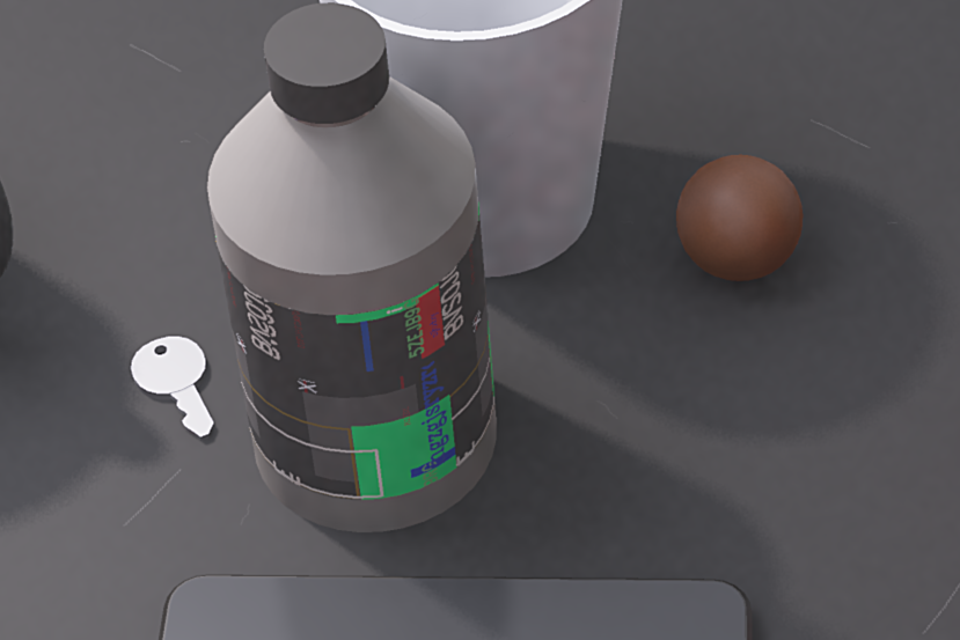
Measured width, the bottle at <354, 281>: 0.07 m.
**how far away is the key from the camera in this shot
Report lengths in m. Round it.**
0.87 m

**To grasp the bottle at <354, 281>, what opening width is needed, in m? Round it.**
0.07 m

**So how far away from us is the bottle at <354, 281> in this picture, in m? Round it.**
0.75 m

